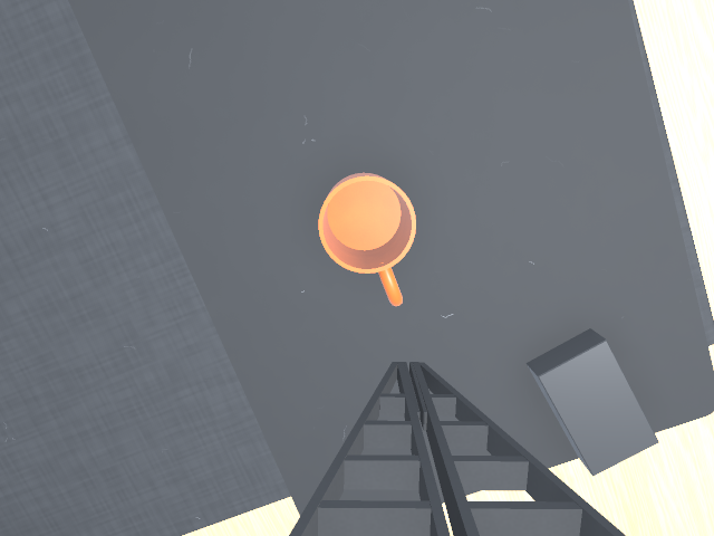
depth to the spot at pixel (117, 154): 0.404m.
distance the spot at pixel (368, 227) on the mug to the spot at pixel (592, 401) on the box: 0.236m.
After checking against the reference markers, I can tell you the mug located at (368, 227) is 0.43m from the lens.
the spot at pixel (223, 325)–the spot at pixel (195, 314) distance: 0.026m.
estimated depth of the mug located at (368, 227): 0.43m.
